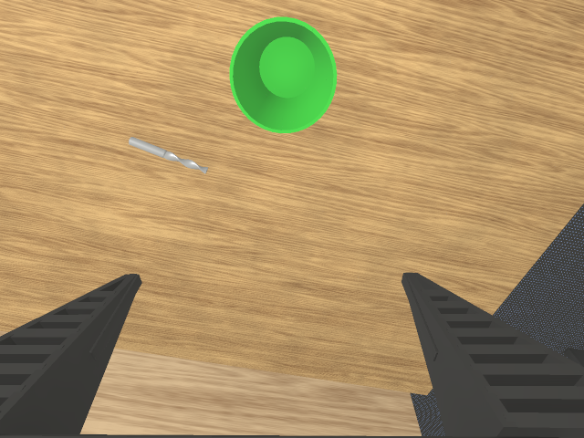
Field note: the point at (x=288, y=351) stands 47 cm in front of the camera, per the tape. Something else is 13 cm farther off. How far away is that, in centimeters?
60
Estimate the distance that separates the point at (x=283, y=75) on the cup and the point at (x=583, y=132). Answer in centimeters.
27.3
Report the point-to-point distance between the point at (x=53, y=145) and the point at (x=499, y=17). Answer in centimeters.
40.4
